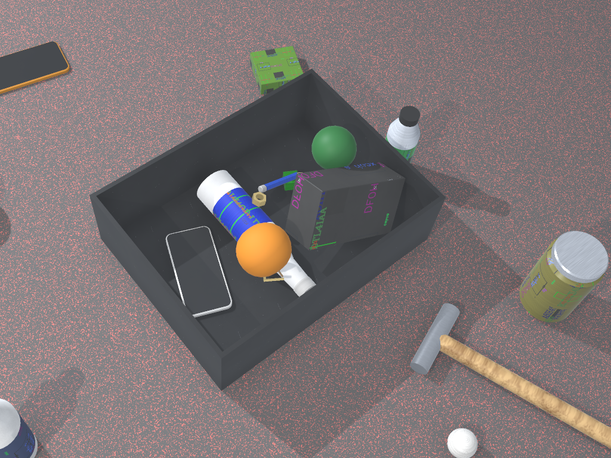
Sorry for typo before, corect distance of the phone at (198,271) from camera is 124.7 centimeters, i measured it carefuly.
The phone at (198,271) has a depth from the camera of 124.7 centimeters.
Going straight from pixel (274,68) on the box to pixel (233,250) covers 39 centimeters.
